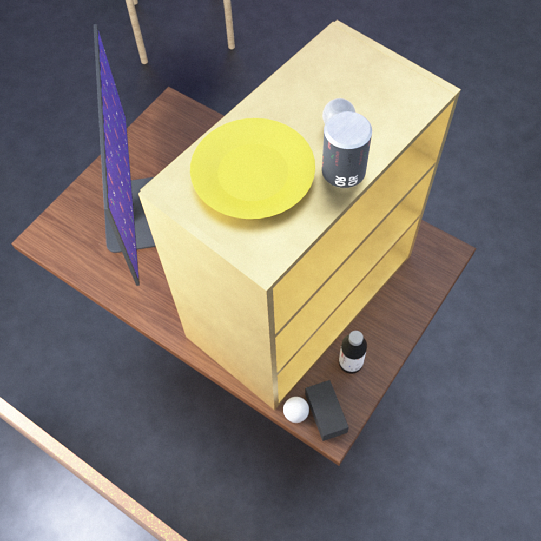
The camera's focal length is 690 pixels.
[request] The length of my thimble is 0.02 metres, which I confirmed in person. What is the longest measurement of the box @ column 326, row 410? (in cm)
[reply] 12.2
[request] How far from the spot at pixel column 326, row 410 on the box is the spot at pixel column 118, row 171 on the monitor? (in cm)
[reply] 71.5
